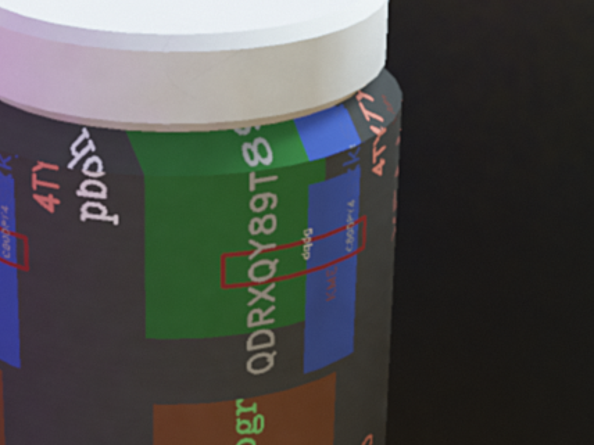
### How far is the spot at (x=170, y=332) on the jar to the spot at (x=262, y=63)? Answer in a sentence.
They're about 4.3 centimeters apart.

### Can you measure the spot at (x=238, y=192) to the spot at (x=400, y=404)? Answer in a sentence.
It comes to 14.9 centimeters.

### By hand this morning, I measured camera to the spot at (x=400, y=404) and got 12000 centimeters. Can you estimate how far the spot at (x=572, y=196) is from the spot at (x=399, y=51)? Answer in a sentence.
My estimate is 5.1 centimeters.

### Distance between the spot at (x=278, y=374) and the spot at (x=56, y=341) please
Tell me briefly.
Roughly 3.4 centimeters.

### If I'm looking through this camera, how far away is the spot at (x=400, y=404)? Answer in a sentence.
About 43.2 centimeters, going by the photo. Is 12000 centimeters a typo?

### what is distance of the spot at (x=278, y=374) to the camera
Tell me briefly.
30.8 centimeters or so.

